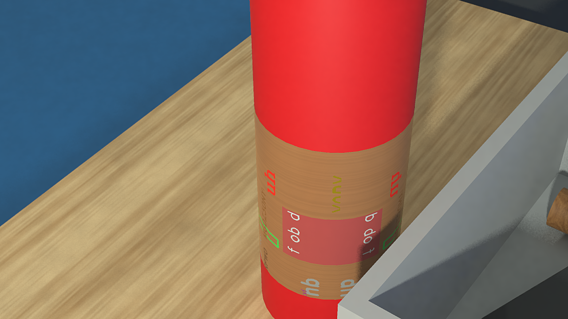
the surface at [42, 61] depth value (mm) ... 1961
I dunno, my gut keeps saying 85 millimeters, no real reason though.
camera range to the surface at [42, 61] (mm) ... 1961
